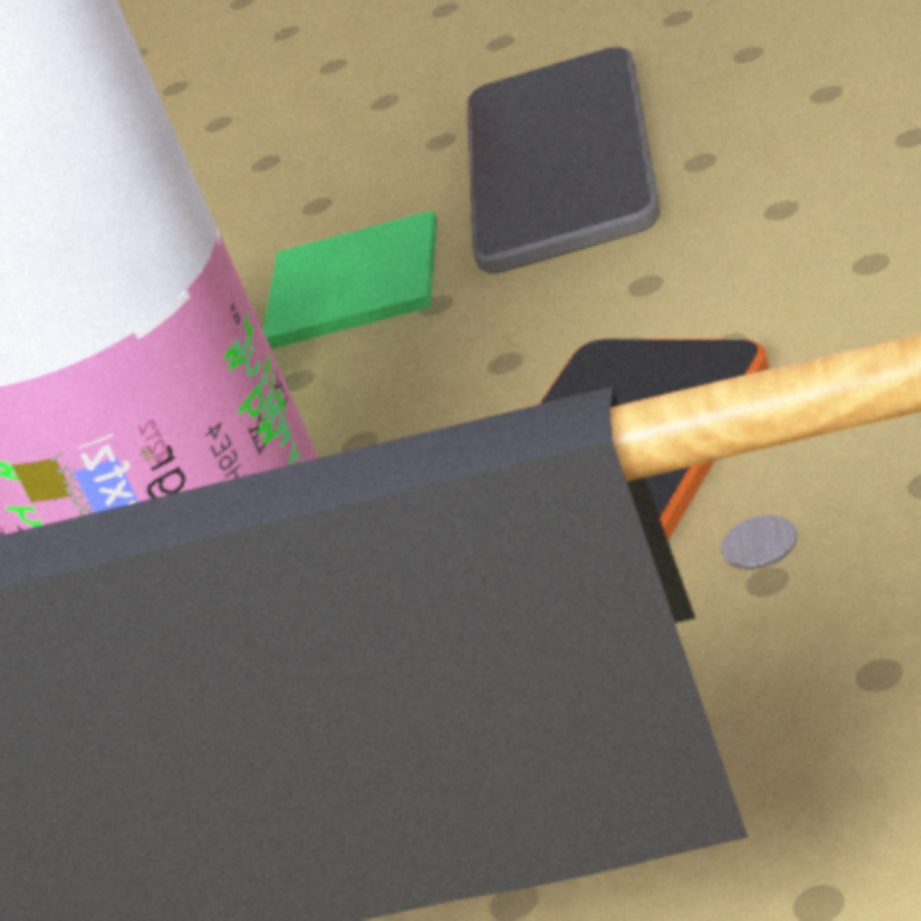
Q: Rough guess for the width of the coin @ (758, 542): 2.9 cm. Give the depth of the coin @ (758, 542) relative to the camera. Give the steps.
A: True size ≈ 2.2 cm
Endpoints: (722, 554), (795, 530)
Size in the image = sqrt((795 - 722)^2 + (554 - 530)^2) = 77 px
Focal length ≈ 2430 px
Depth = focal length * true size / size in the image = 2430 * 2.2 / 77 = 69.4 cm
